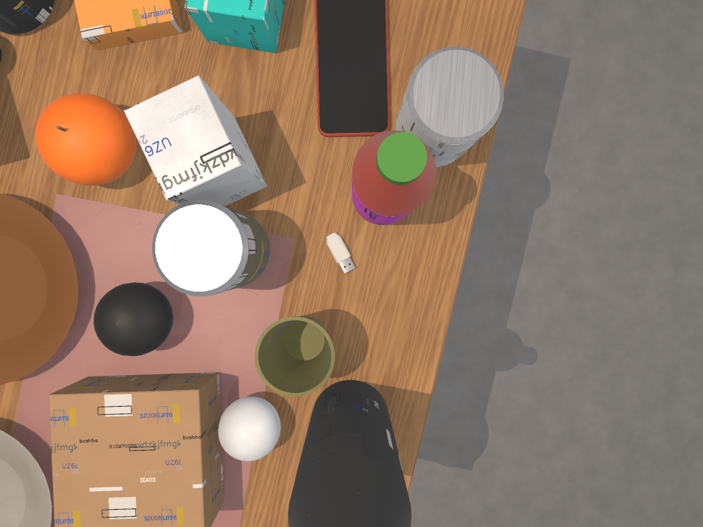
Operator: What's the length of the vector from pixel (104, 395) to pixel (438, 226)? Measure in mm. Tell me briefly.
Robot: 335 millimetres or so.
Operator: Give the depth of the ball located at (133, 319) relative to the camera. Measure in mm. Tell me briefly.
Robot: Roughly 432 millimetres.
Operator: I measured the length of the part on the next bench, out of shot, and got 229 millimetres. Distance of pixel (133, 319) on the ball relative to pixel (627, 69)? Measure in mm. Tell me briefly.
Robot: ~1456 millimetres
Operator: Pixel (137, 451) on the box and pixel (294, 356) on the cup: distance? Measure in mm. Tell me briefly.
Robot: Roughly 157 millimetres in a straight line.
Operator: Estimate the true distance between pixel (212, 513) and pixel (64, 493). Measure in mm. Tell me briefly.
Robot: ~125 millimetres
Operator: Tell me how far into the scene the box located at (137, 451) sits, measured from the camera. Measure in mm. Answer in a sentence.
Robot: That's 432 millimetres.
